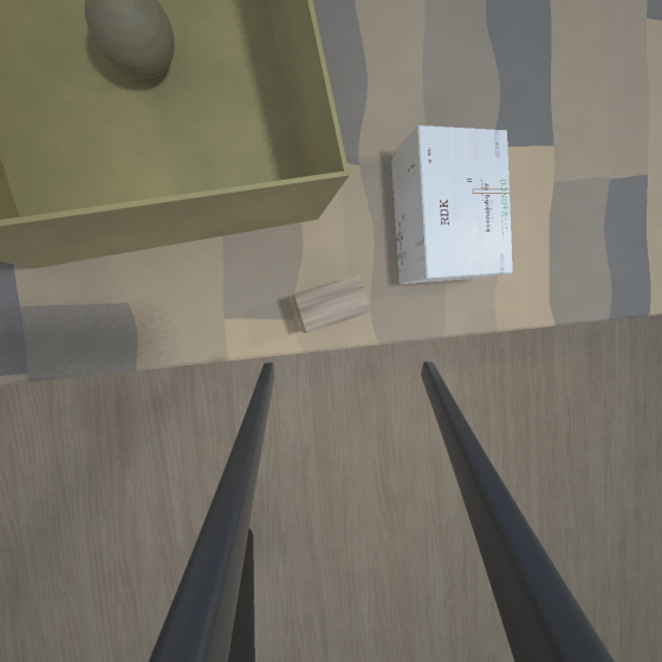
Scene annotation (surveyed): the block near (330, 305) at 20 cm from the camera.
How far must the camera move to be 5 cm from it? 15 cm
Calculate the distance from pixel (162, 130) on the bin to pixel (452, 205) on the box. About 18.1 cm
